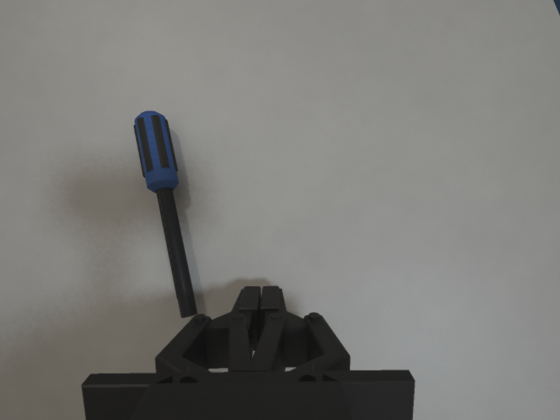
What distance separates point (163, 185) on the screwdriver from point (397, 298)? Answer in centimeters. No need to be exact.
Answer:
14 centimeters
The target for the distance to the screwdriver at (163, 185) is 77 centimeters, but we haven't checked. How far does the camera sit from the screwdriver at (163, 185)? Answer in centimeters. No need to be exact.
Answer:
19 centimeters
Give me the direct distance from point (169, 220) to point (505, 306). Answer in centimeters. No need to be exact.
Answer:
18 centimeters
